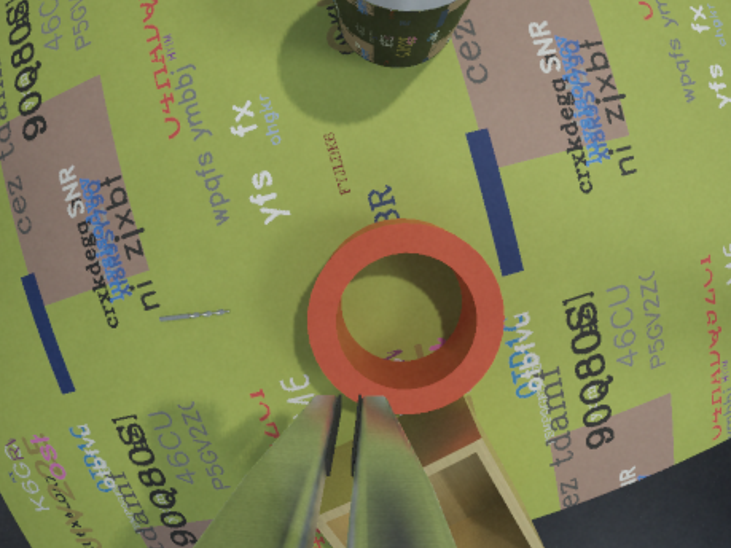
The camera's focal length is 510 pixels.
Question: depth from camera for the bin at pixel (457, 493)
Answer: About 13.2 in.

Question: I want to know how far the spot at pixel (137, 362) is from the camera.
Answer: About 12.9 in.

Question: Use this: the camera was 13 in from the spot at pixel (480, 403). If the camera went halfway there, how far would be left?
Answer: 6.5 in.

